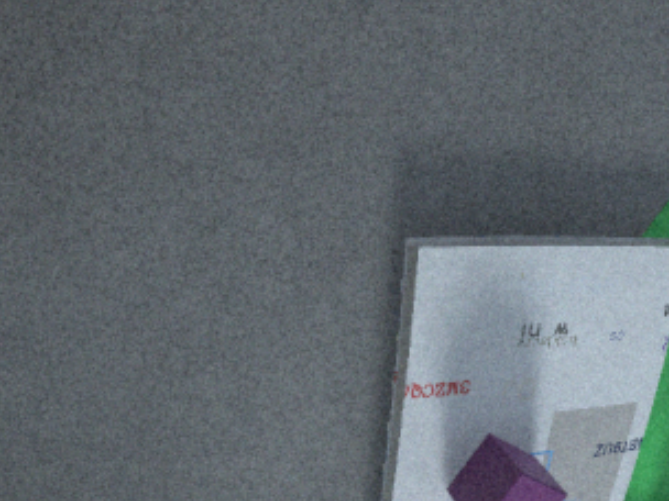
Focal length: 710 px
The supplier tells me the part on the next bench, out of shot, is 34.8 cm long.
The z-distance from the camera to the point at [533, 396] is 34.3 cm.
